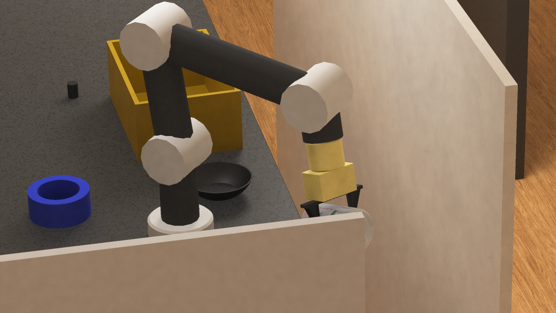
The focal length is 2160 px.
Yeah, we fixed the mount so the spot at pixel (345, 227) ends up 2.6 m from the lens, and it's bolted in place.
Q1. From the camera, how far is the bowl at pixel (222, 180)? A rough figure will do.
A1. 3.1 m.

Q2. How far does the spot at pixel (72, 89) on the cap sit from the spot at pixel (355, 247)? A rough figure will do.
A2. 0.9 m.

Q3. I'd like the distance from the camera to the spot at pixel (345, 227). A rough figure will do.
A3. 2.6 m.

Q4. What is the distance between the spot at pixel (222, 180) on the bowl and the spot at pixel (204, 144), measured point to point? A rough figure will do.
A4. 0.2 m.

